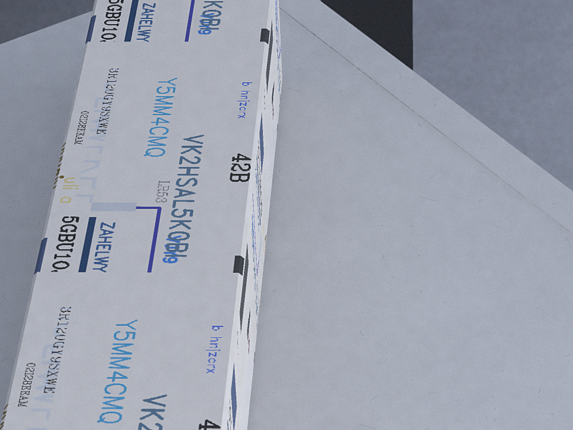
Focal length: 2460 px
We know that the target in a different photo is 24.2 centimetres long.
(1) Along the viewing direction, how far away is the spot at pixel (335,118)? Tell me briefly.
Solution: Maybe 63.7 centimetres.
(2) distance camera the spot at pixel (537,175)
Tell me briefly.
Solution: About 61.2 centimetres.
